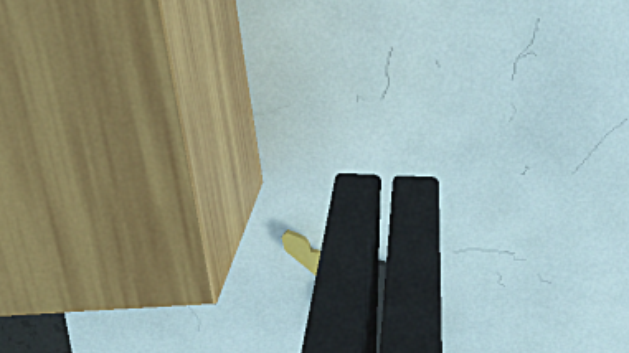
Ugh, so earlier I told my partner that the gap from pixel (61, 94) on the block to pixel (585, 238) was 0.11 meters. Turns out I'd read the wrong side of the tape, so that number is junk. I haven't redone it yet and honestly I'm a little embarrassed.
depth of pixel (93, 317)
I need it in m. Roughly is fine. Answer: 0.28
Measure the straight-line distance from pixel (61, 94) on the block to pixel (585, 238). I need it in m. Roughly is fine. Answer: 0.14
